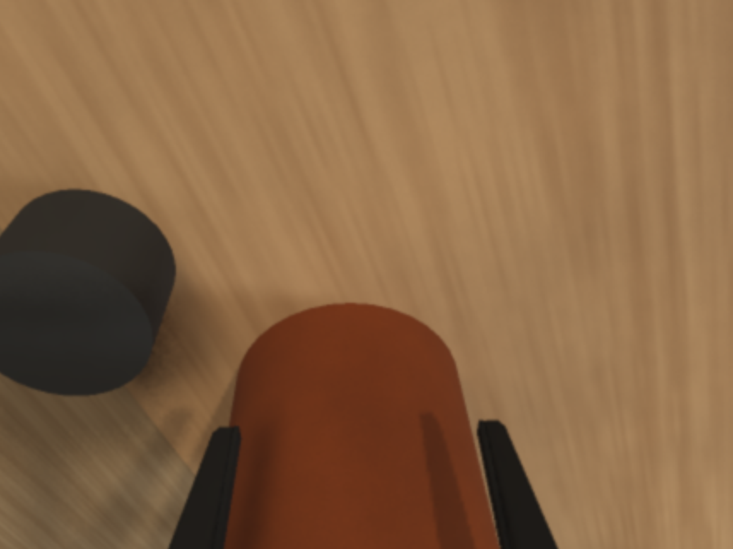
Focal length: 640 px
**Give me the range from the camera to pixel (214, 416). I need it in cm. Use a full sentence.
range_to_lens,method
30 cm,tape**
The camera is separated from pixel (214, 416) by 30 cm.

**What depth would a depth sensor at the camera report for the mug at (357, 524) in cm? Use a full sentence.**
The mug at (357, 524) has a depth from the camera of 18.1 cm.

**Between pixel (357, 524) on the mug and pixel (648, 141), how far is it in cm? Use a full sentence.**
The 3D distance between pixel (357, 524) on the mug and pixel (648, 141) comes to 16.5 cm.

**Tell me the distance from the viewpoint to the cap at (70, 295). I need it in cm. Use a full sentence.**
Seen from the camera, the cap at (70, 295) lies at a depth of 20.7 cm.

